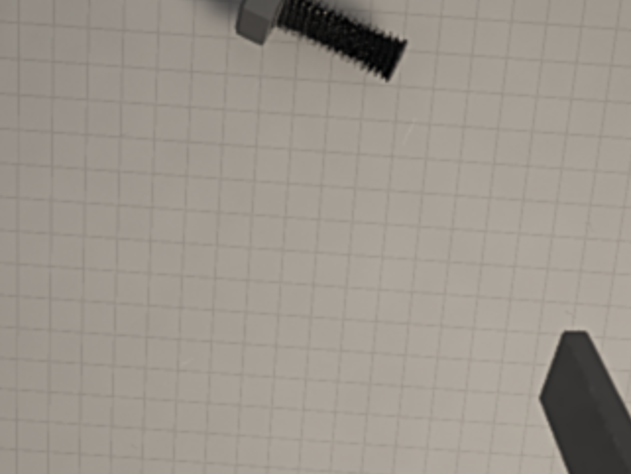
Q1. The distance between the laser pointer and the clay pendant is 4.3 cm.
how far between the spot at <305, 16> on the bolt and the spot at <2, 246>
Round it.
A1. Roughly 10 cm

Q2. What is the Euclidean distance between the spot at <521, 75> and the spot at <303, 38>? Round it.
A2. Roughly 6 cm

